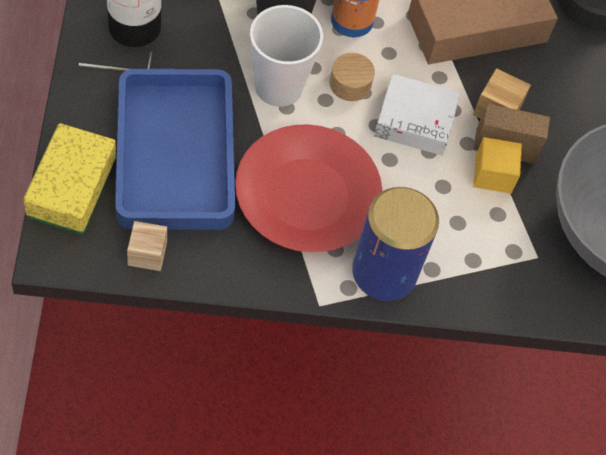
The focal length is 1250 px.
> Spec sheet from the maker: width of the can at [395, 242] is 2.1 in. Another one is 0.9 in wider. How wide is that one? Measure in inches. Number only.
3
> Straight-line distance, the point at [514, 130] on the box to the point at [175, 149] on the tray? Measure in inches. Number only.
11.7
